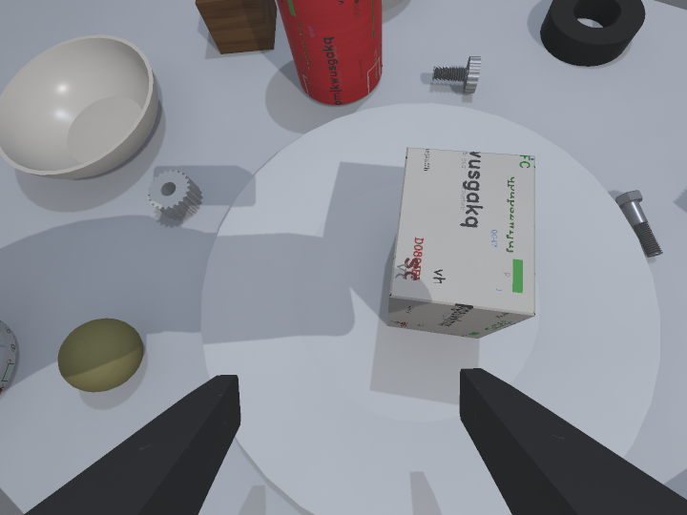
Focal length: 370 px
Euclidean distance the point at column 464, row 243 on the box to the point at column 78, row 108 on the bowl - 0.334 m
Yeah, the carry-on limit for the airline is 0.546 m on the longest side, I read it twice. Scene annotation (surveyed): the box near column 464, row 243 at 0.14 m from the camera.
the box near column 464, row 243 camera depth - 0.14 m
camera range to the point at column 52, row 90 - 0.287 m
